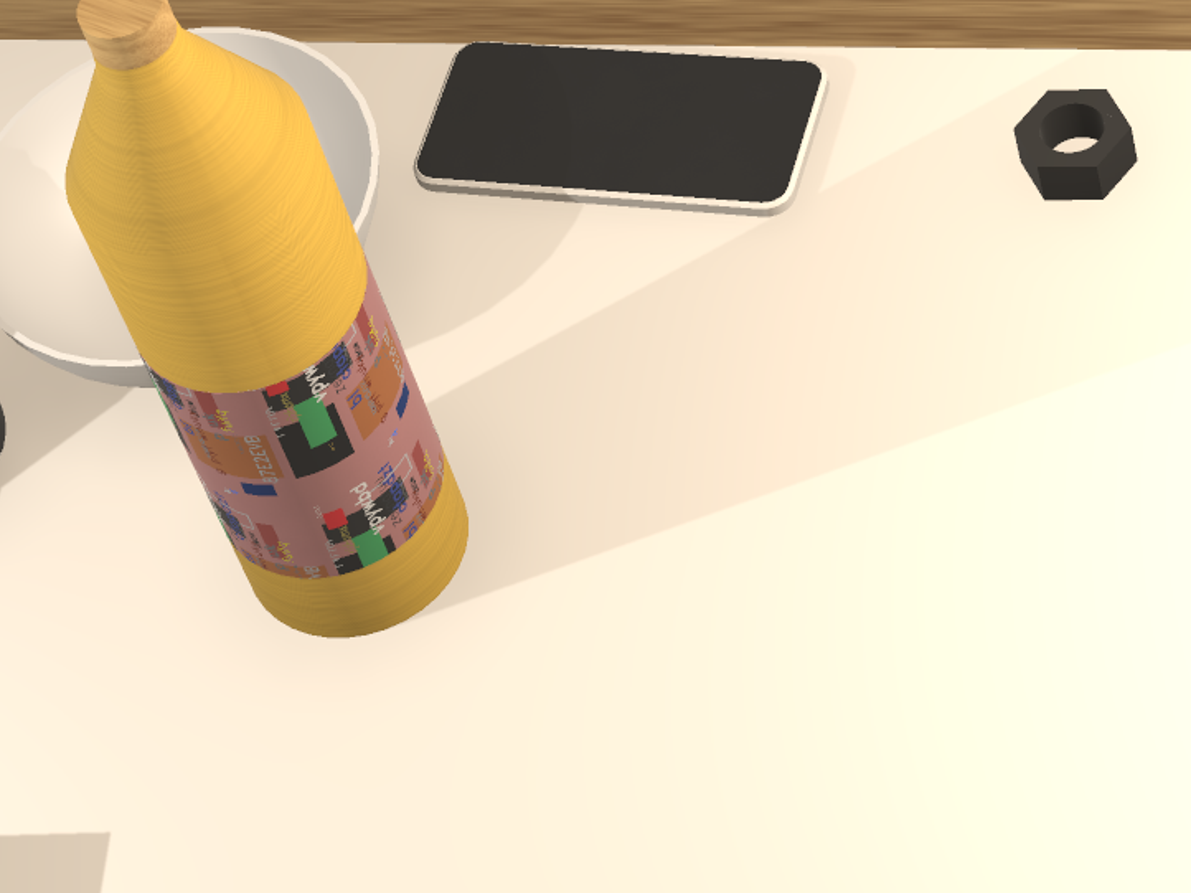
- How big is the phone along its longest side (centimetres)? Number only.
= 16
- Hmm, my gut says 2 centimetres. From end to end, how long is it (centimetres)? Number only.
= 16
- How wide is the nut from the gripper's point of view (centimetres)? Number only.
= 4
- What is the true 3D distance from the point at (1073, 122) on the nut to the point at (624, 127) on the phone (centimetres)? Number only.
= 18
